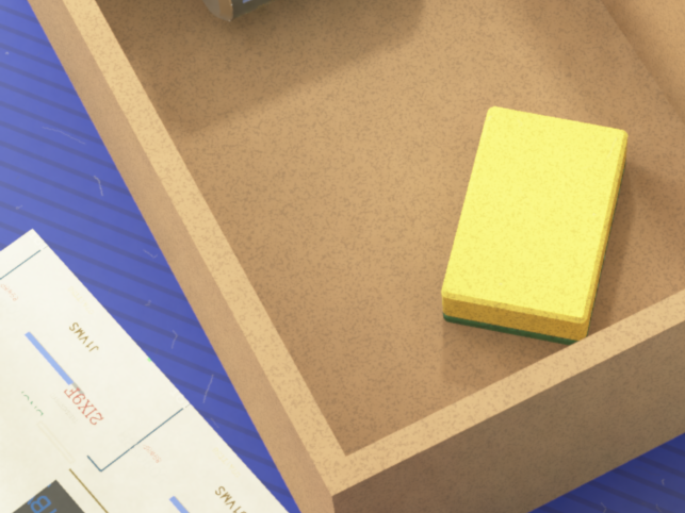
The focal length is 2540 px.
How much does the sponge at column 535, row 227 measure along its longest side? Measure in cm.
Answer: Approximately 10.5 centimetres.
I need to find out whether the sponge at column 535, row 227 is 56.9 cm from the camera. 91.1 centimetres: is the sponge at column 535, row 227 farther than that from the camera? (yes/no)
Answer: Yes.
